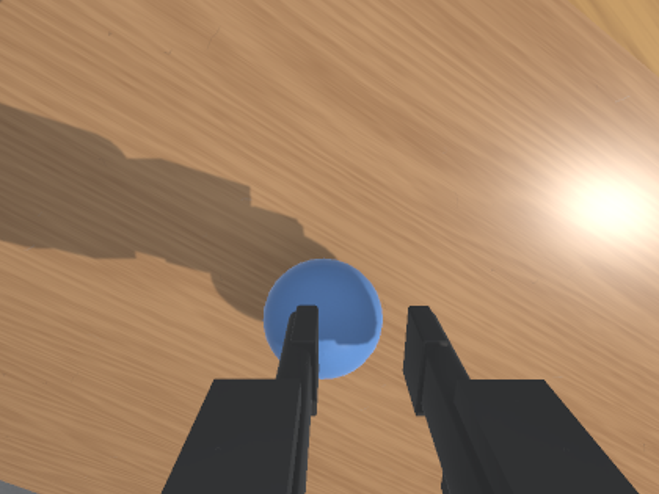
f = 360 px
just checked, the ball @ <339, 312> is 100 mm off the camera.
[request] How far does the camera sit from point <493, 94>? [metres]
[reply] 0.113
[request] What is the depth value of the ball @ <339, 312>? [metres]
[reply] 0.1
